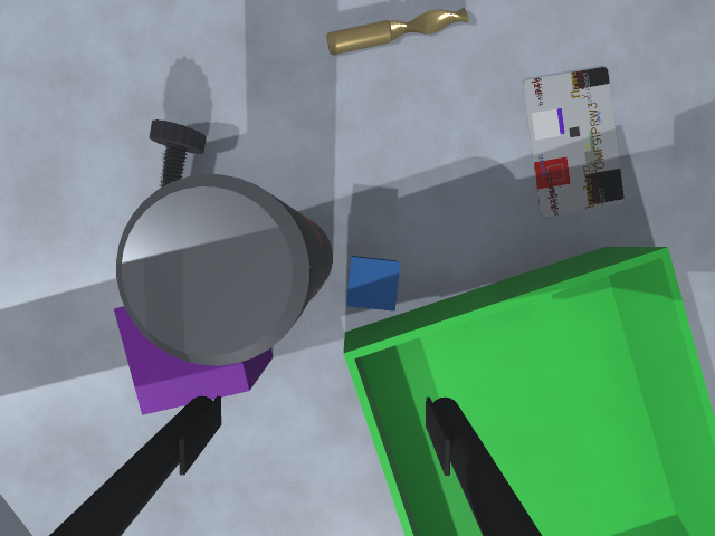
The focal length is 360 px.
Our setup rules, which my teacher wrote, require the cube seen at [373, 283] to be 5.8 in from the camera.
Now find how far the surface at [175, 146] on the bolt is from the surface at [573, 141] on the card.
The direct distance between the surface at [573, 141] on the card and the surface at [175, 146] on the bolt works out to 9.5 in.

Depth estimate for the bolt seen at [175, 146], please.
The z-distance from the camera to the bolt seen at [175, 146] is 8.1 in.

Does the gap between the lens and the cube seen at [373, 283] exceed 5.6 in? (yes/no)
yes

